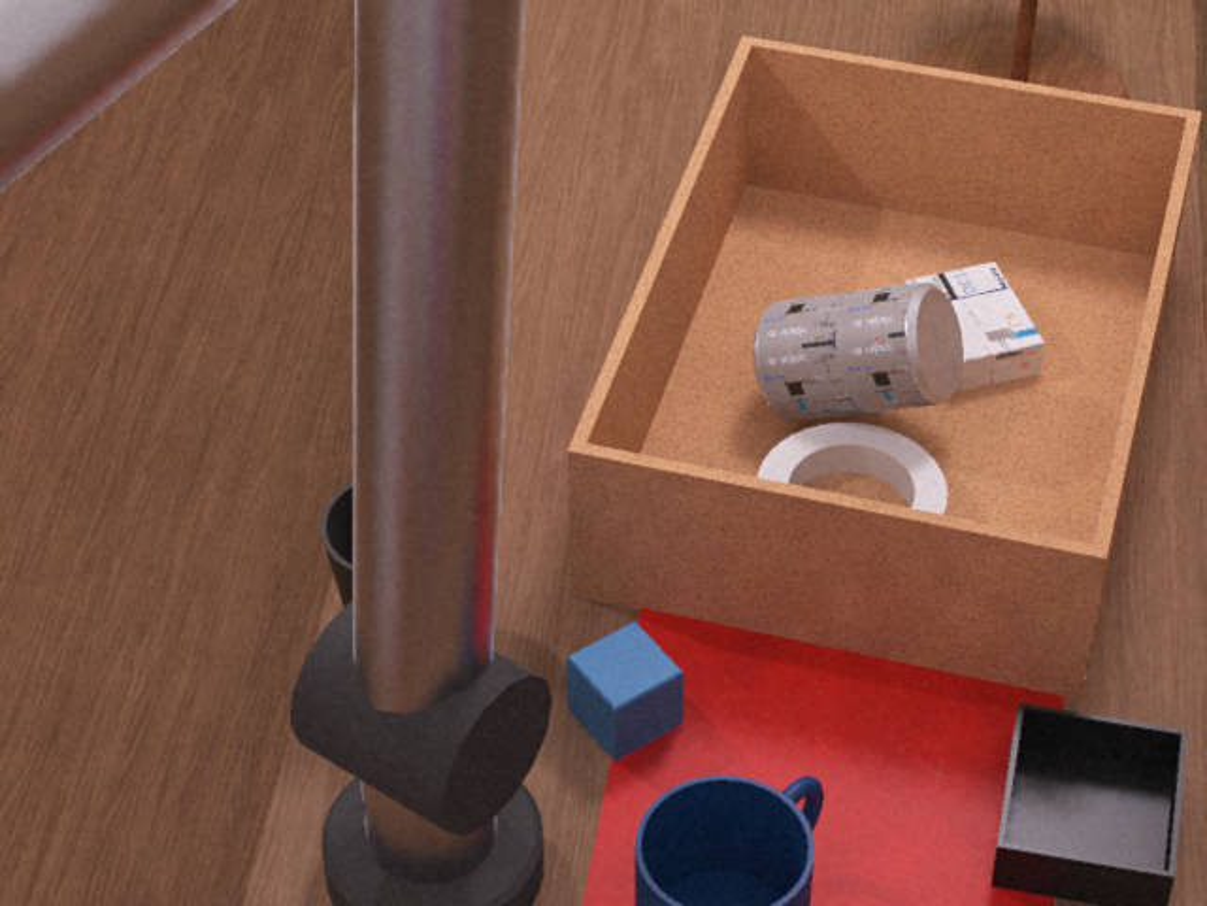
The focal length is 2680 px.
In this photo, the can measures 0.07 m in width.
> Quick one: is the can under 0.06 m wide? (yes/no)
No
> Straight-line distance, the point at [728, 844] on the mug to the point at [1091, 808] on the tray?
I get 0.2 m.
